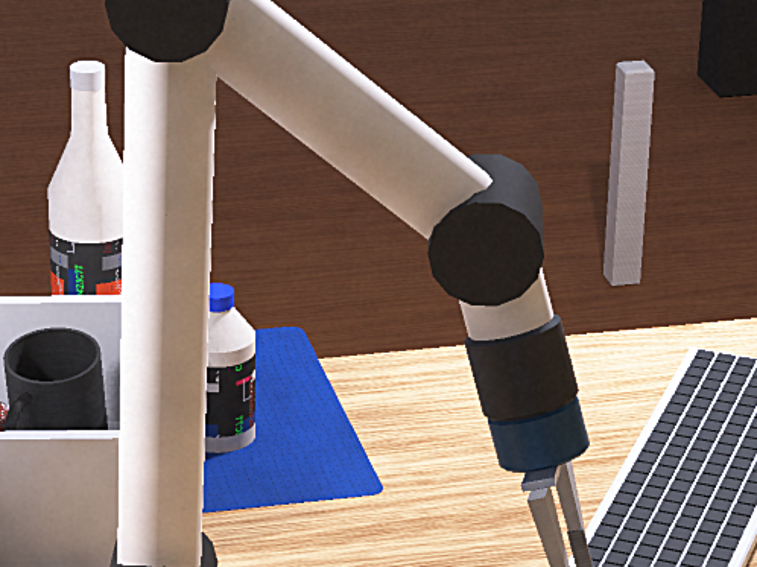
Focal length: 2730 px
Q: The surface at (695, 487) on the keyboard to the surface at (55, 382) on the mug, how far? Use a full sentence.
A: The distance from the surface at (695, 487) on the keyboard to the surface at (55, 382) on the mug is 0.54 meters.
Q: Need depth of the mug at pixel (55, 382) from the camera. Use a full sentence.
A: The depth of the mug at pixel (55, 382) is 2.21 meters.
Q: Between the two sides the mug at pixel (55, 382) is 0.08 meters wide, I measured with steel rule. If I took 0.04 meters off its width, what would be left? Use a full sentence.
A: Going by the figure you gave, it's 0.04 meters.
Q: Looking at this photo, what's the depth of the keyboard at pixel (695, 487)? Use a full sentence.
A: The z-distance from the camera to the keyboard at pixel (695, 487) is 2.33 meters.
